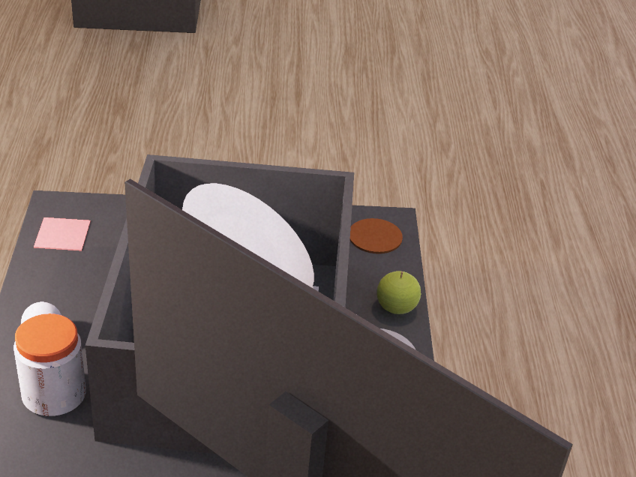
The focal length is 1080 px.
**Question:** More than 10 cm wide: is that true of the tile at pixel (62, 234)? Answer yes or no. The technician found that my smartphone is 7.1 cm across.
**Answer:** No

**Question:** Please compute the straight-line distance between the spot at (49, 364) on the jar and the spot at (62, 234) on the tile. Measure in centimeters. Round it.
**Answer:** About 39 cm

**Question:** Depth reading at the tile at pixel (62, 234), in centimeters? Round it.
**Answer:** About 169 cm

